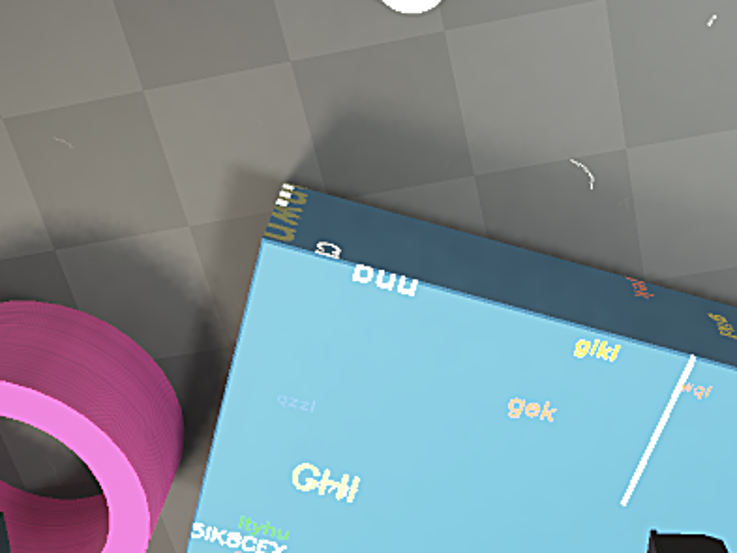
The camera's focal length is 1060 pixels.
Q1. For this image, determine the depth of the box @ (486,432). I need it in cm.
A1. approx. 33.9 cm

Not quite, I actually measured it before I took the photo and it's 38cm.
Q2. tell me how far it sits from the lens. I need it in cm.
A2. 38 cm

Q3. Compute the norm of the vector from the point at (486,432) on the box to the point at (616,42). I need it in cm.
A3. approx. 14.3 cm

